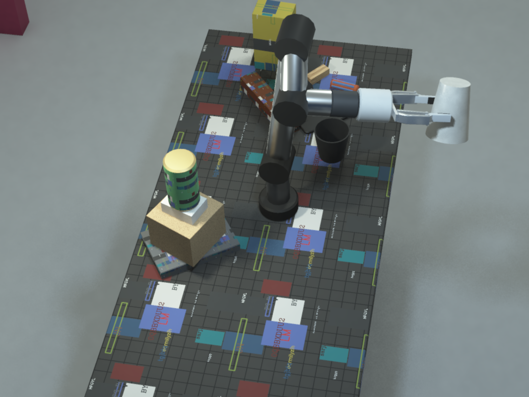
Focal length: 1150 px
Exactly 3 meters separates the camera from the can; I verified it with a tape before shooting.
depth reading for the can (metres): 3
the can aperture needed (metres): 0.08
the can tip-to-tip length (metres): 0.17
